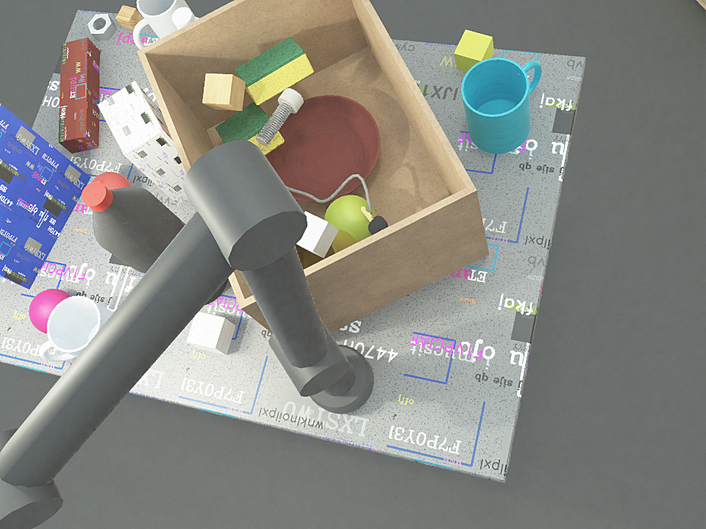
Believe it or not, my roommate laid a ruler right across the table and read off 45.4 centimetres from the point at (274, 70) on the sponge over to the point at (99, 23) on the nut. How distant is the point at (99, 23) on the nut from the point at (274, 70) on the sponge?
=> 45.4 centimetres
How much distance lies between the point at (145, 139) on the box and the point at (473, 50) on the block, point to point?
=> 48 centimetres
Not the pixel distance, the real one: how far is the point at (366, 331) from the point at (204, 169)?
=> 56.8 centimetres
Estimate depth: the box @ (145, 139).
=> 110.5 centimetres
